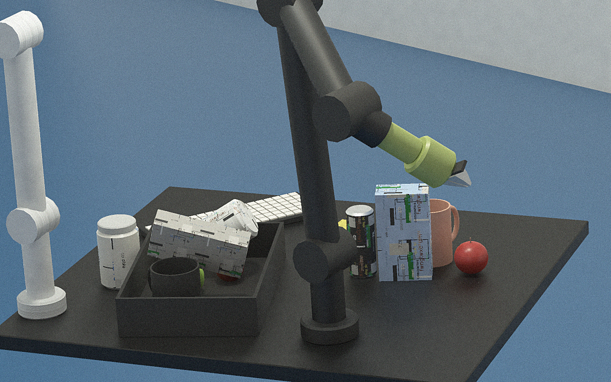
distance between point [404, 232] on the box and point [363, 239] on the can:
0.3 ft
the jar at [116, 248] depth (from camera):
15.6 ft
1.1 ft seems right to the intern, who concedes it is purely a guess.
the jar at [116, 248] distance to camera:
15.6 ft
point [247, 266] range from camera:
15.9 ft
